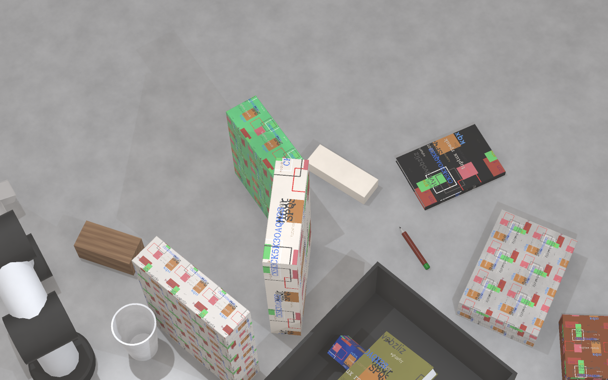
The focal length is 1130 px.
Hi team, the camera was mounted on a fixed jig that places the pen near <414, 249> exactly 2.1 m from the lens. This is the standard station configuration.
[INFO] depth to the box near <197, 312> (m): 1.8
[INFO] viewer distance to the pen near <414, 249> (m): 2.1
